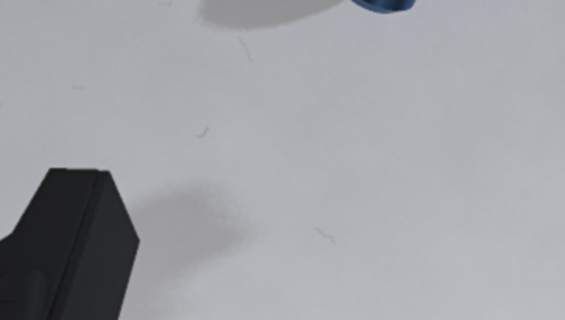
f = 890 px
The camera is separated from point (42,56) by 203 millimetres.
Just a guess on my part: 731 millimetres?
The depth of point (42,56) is 203 millimetres.
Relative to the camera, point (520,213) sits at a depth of 218 millimetres.
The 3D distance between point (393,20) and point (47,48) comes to 75 millimetres.
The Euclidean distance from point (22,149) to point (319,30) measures 77 millimetres.
